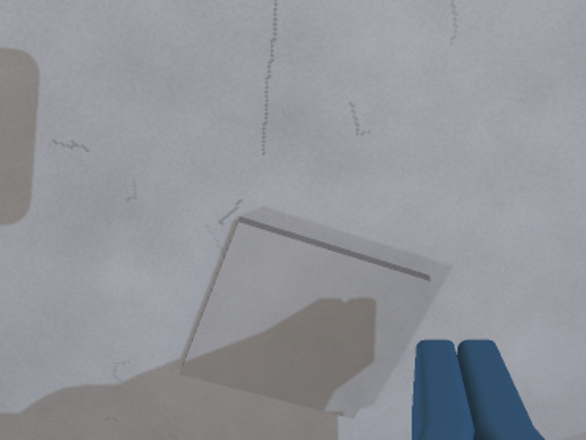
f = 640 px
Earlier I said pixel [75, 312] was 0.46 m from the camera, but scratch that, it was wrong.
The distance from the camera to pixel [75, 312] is 0.18 m.
